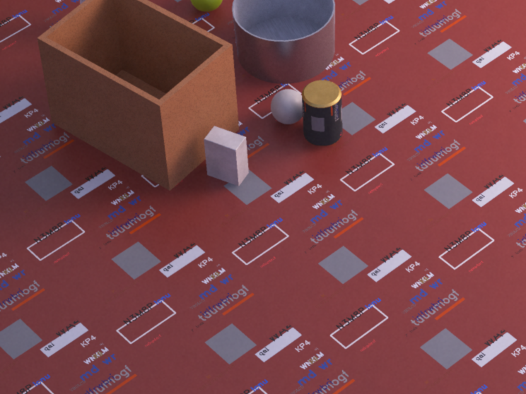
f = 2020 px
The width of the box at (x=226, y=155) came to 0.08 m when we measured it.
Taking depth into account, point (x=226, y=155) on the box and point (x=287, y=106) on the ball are 0.18 m apart.
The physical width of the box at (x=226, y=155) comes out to 0.08 m.
